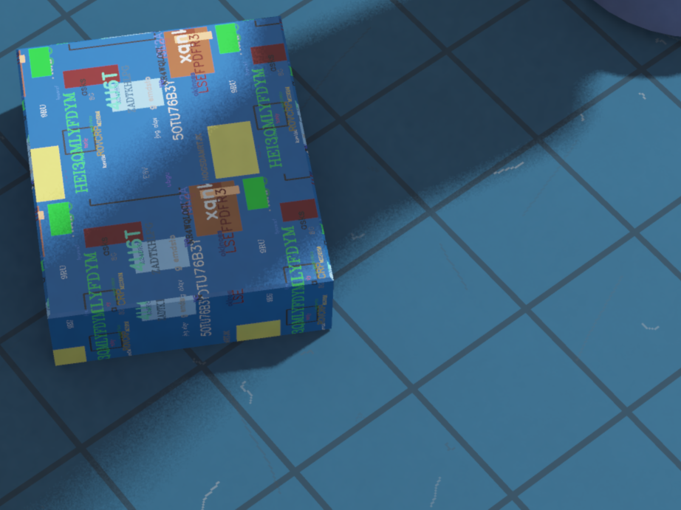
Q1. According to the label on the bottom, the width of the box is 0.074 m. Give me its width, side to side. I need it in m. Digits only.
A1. 0.074

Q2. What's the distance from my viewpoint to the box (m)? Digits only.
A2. 0.6

